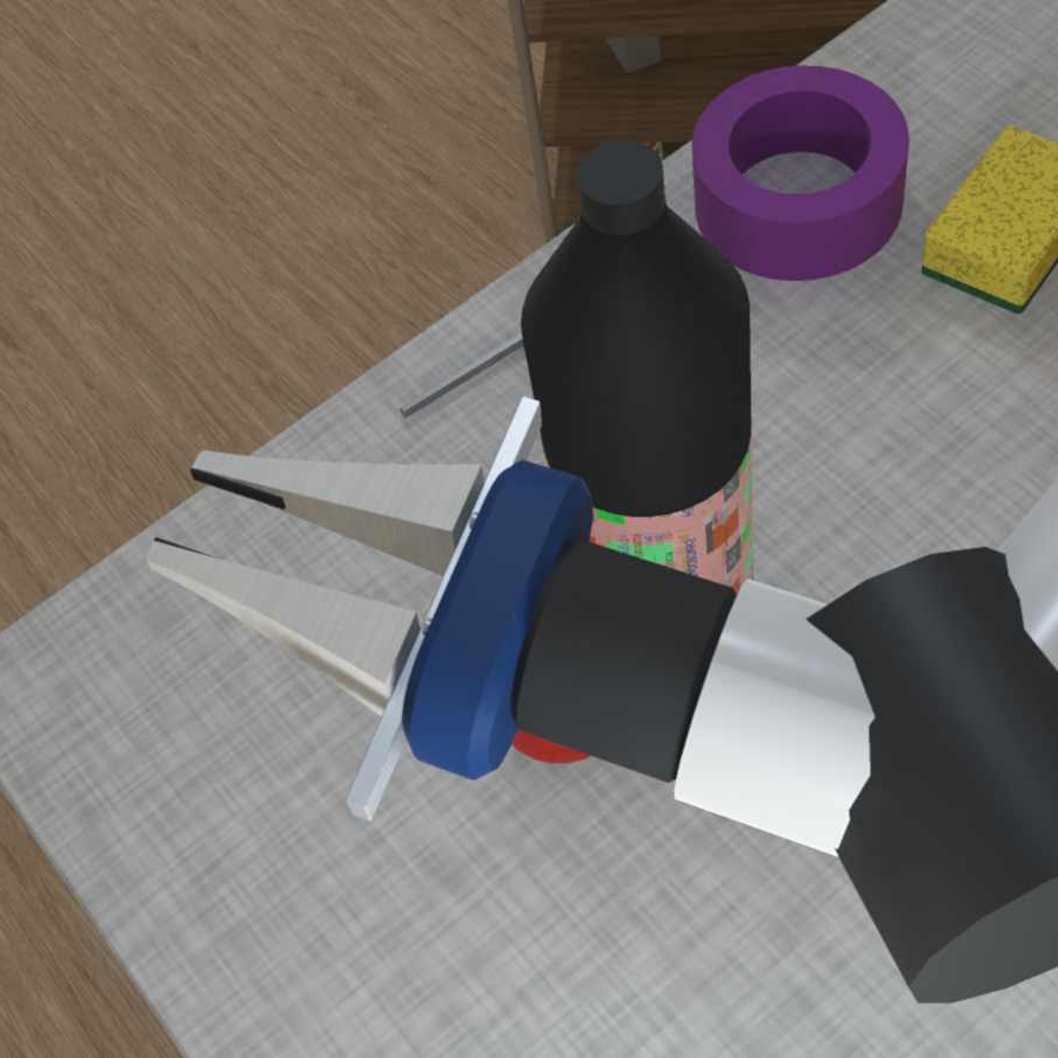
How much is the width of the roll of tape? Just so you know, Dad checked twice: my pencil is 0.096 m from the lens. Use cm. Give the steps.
Distance from the camera ≈ 93.8 cm
Endpoints: (694, 173), (905, 173)
Size in the image = 905 - 694 = 211 px
Focal length ≈ 1740 px
Actual size = distance from the camera × size in the image / focal length = 93.8 × 211 / 1740 = 11.4 cm
